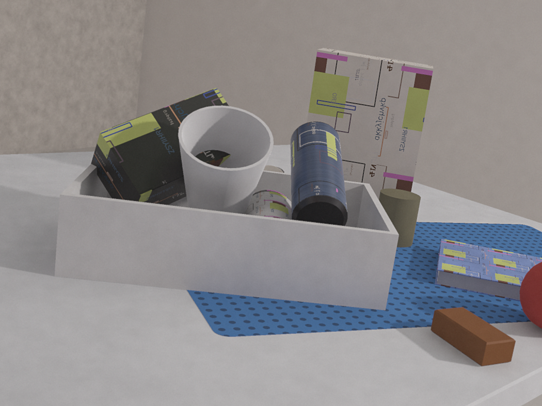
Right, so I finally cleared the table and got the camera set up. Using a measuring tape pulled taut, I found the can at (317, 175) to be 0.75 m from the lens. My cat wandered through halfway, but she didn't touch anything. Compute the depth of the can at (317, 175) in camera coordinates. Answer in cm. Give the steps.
Distance ≈ 75.0 cm (your figure)
There's nothing to calculate: the depth is 75.0 cm.
